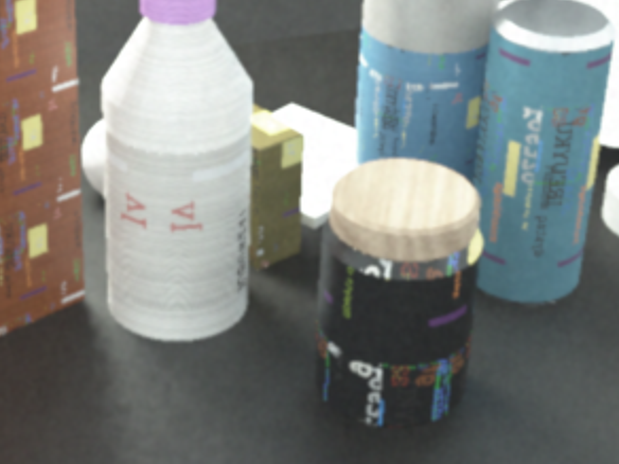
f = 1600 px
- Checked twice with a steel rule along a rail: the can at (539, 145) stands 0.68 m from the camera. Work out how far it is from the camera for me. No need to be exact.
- 0.68 m.
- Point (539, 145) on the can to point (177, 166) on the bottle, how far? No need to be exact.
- 0.16 m.
